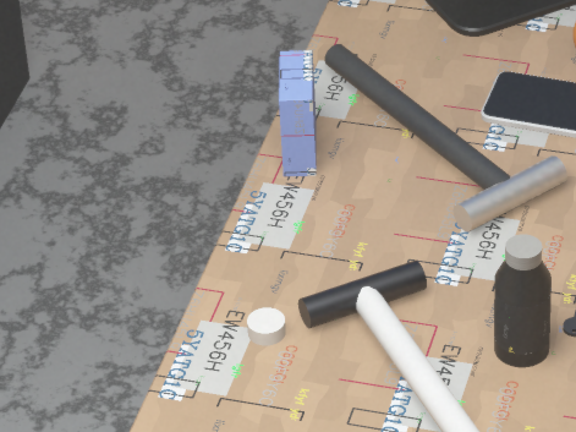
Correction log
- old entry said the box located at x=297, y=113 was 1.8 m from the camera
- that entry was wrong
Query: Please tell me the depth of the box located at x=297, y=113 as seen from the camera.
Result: I'd estimate 2.28 m.
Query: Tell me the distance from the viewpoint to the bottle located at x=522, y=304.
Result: About 2.08 m.
